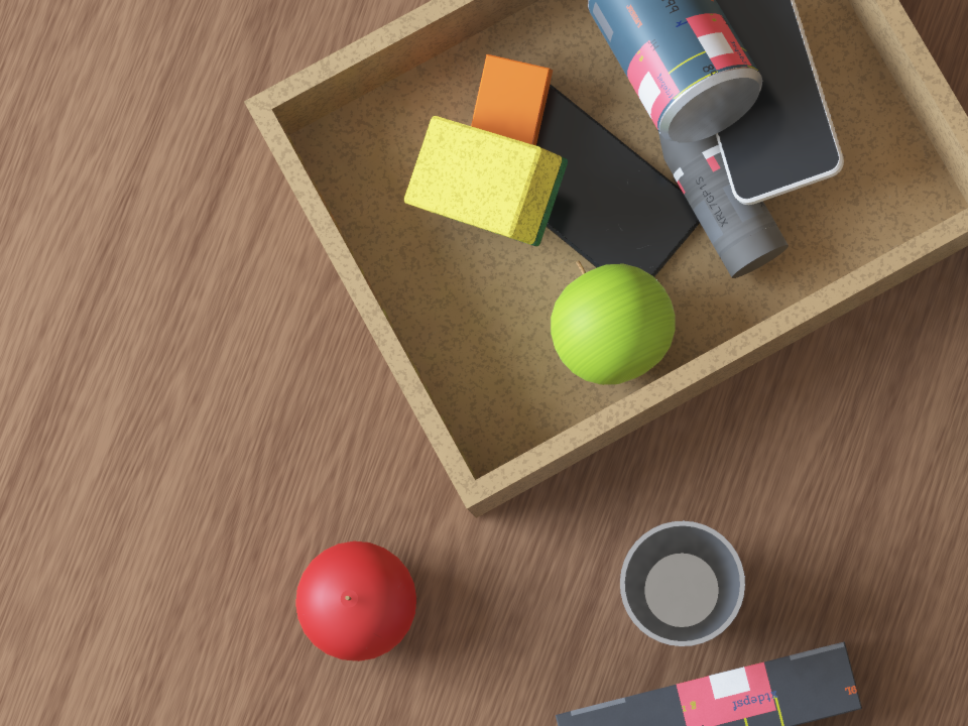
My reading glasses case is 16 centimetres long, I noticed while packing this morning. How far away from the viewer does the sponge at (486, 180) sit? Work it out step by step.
Physical size ≈ 6.0 cm
Endpoints: (471, 225), (501, 135)
Size in pixels = sqrt((501 - 471)^2 + (225 - 135)^2) = 95 px
Focal length ≈ 2430 px
Distance = focal length * physical size / size in pixels = 2430 * 6.0 / 95 = 153.5 cm
